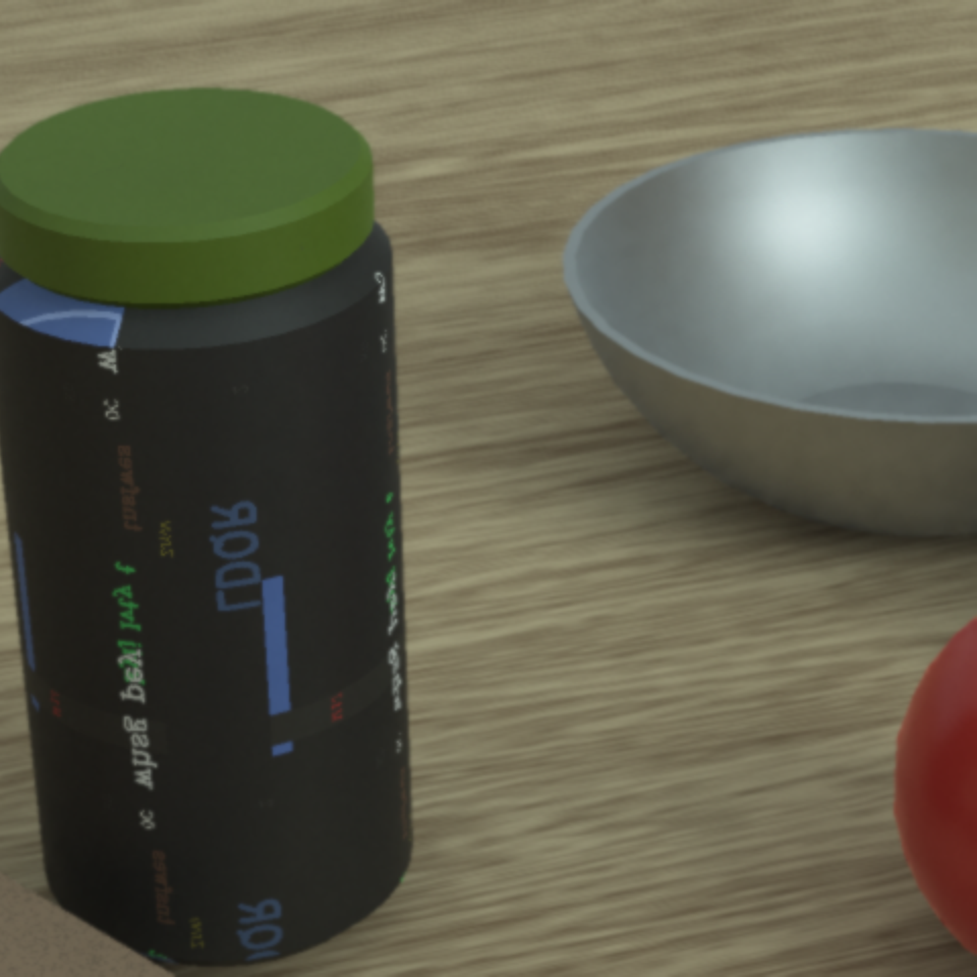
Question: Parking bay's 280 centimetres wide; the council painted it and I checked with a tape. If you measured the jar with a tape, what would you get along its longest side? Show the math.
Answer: Depth ≈ 54.6 cm
Edges: (168, 91), (259, 961)
Apparent size = √((259 - 168)² + (961 - 91)²) = 875 px
Focal length ≈ 2970 px
Real size = depth × apparent size / focal length = 54.6 × 875 / 2970 = 16.1 cm
